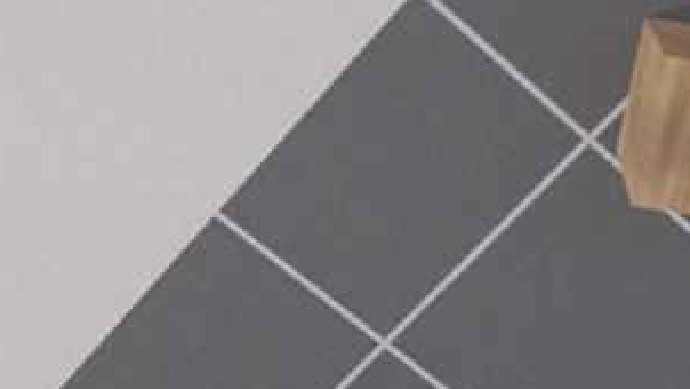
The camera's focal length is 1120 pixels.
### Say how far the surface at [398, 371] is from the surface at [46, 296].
7 cm

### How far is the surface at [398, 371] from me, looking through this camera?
22.3 cm

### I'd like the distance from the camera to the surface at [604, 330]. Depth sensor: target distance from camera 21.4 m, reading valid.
Roughly 21.4 cm. The 21.4 m figure must have the wrong number or unit.

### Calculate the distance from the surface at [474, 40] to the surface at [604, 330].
6.3 cm

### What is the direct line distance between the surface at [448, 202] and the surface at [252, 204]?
3.7 cm

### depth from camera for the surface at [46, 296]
22.7 cm

